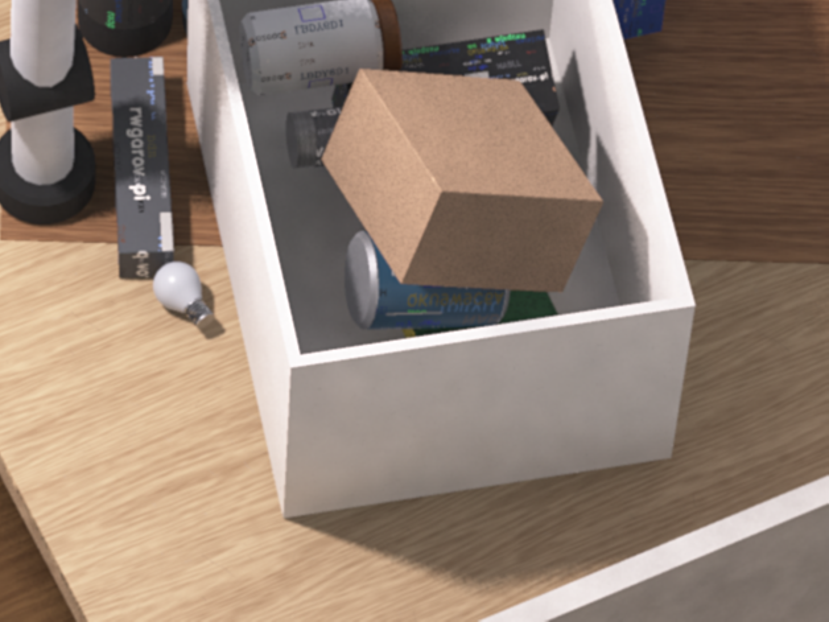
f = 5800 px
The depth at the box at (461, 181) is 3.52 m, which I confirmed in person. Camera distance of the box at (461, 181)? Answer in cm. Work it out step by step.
Distance ≈ 352.0 cm (from the question)
Answer: 352.0 cm
